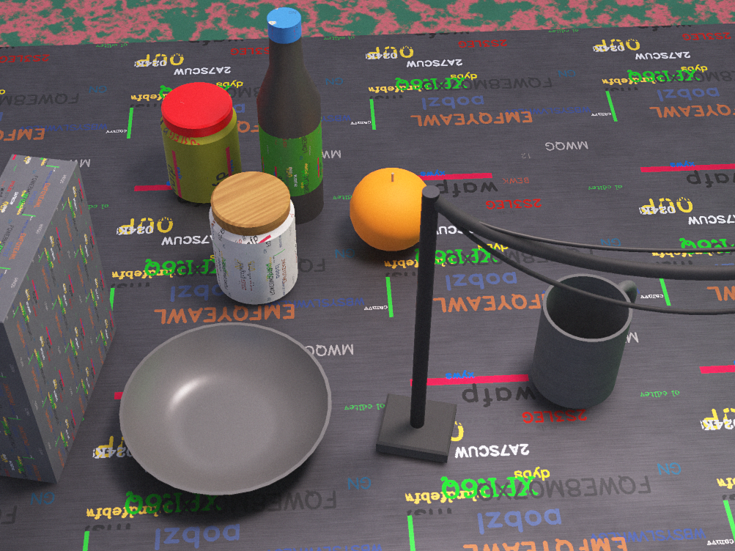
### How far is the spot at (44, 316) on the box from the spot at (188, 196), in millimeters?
318 millimeters

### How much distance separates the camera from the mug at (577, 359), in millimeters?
1043 millimeters

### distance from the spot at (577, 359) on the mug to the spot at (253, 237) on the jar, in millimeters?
302 millimeters

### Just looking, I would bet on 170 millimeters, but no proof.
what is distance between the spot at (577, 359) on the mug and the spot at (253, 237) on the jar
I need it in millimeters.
302 millimeters

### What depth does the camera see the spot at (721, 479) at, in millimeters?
1046 millimeters

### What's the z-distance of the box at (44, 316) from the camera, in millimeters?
961 millimeters

